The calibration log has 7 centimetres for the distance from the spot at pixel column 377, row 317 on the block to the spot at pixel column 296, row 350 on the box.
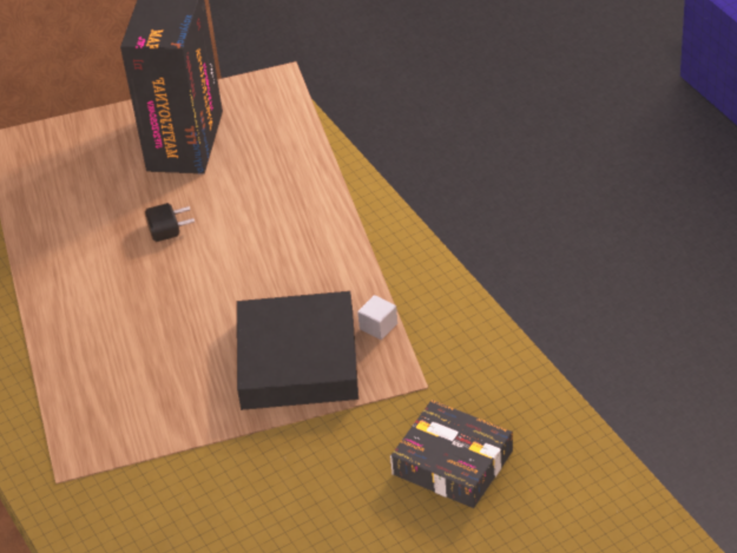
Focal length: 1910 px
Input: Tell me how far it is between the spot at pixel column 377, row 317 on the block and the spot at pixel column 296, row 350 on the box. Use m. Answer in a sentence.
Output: The direct distance between the spot at pixel column 377, row 317 on the block and the spot at pixel column 296, row 350 on the box works out to 0.07 m.
